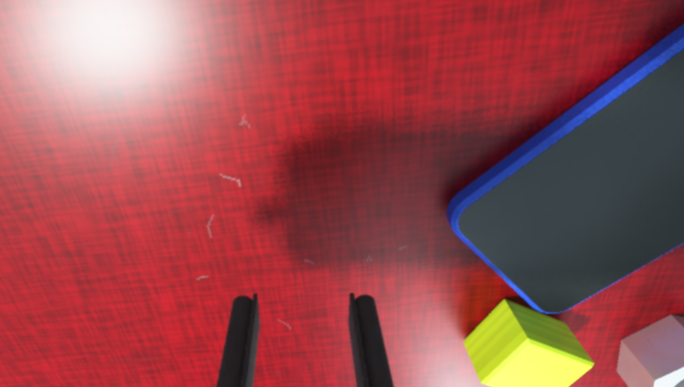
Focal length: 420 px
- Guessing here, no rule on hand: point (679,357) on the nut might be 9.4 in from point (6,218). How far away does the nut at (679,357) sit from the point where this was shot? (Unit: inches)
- about 7.4 in
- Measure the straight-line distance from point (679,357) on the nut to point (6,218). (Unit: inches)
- about 10.6 in
